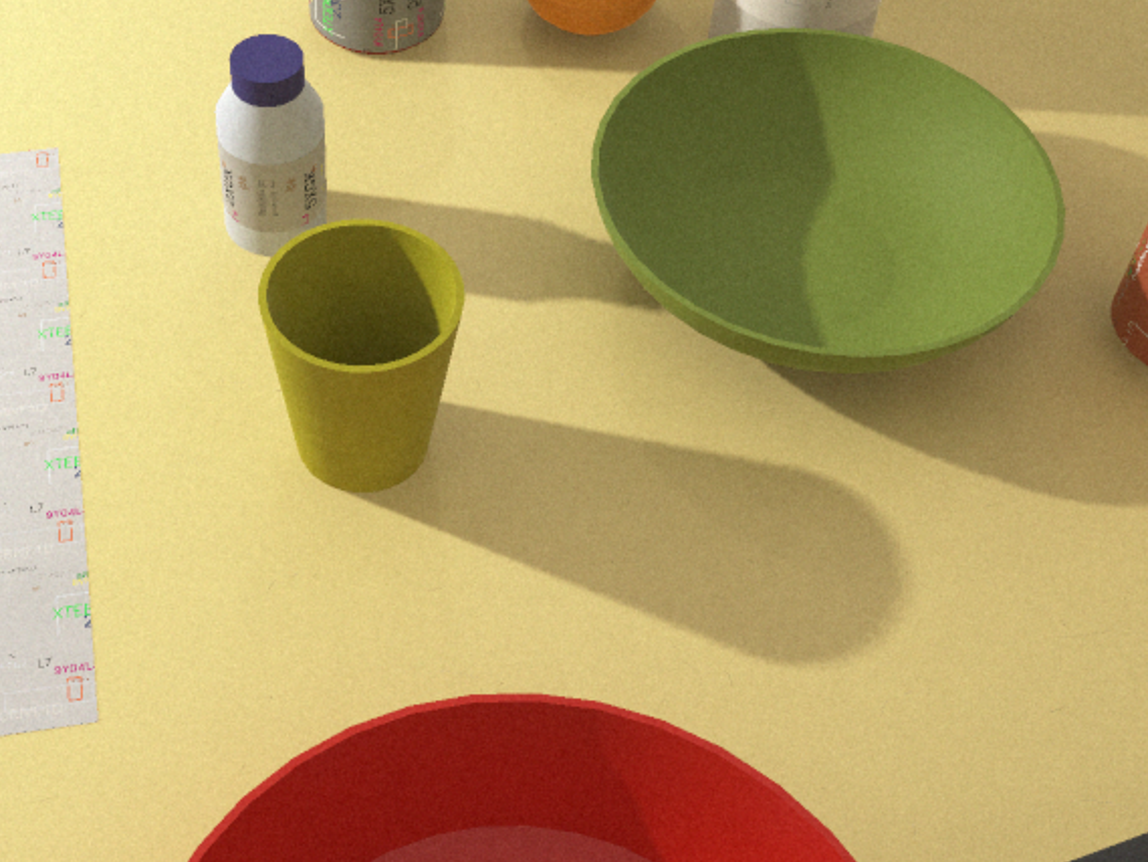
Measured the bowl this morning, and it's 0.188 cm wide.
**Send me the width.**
About 0.188 meters, going by the photo. Is 0.188 cm a typo?

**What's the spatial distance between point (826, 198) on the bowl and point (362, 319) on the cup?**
roughly 0.232 meters

